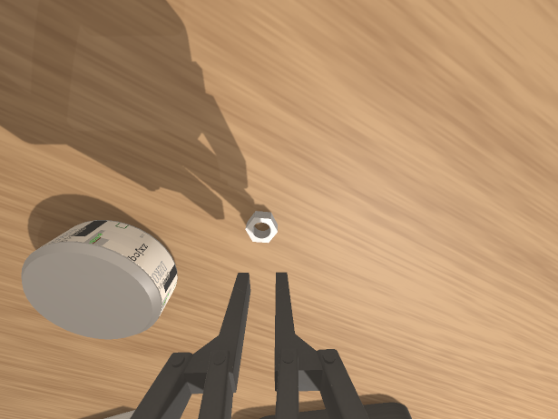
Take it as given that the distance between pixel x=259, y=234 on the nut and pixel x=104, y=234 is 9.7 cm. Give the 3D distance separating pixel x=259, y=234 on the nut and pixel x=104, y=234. 9.7 cm.
